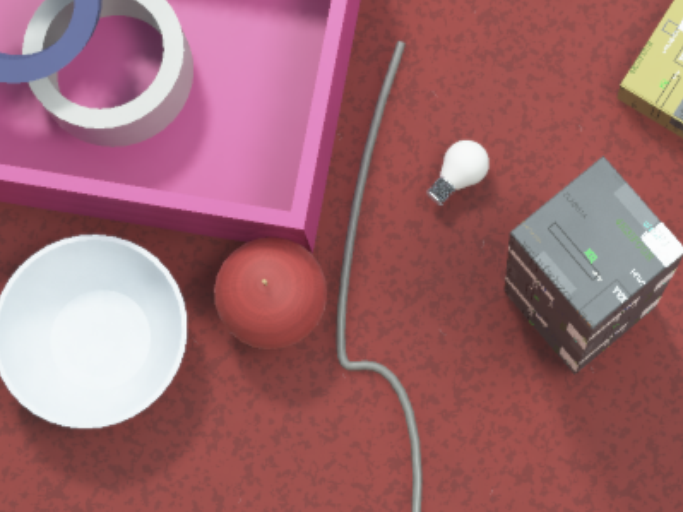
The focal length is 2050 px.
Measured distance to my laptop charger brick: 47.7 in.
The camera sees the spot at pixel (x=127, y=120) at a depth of 50.1 in.
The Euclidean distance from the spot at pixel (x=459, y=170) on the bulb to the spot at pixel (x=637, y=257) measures 8.2 in.
